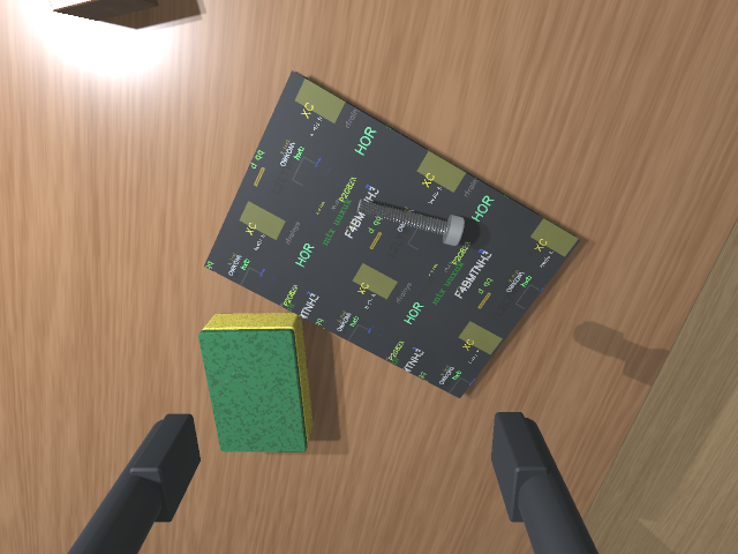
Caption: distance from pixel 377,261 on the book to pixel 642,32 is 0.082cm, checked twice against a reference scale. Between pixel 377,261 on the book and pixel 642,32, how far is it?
Roughly 21cm. The 0.082cm figure must have the wrong number or unit.
